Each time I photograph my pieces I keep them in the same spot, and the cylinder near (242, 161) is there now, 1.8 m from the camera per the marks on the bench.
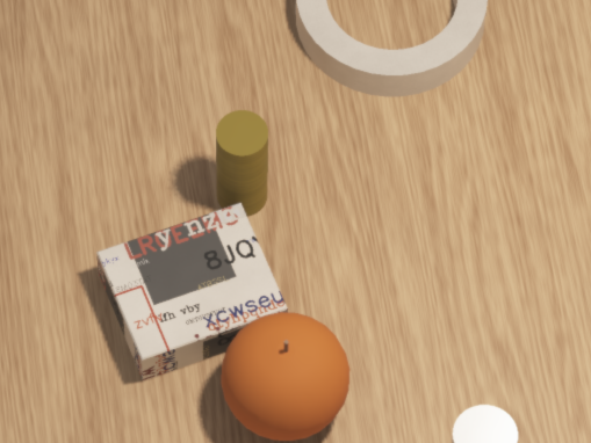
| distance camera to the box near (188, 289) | 1.8 m |
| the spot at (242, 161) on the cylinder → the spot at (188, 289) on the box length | 0.08 m |
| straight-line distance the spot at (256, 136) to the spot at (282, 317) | 0.11 m |
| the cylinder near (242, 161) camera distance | 1.8 m |
